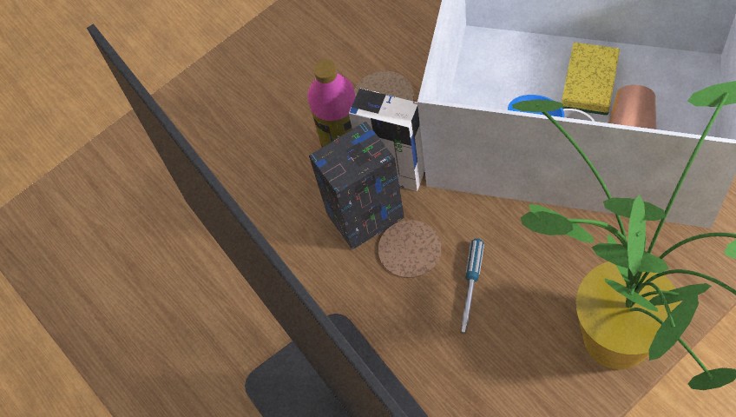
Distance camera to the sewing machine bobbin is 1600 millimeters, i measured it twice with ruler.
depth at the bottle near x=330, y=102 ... 1331 millimeters.
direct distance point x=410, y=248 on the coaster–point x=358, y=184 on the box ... 165 millimeters.
